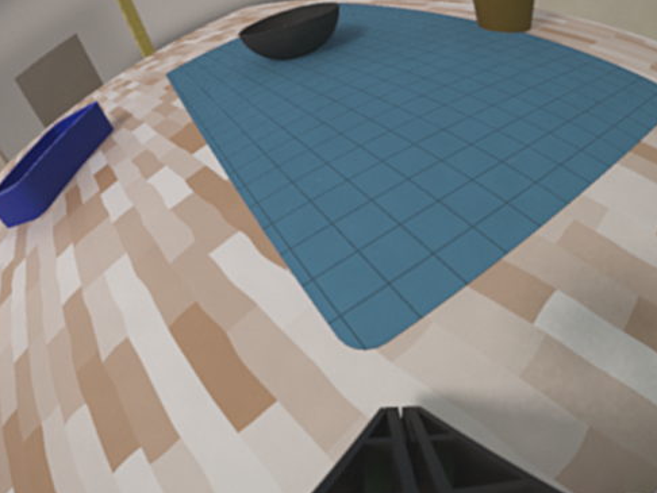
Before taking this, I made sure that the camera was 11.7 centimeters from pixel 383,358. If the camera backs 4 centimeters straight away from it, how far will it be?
That comes to 15.7 centimeters.

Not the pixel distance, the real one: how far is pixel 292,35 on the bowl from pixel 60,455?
A straight line from pixel 292,35 on the bowl to pixel 60,455 would be 36.3 centimeters long.

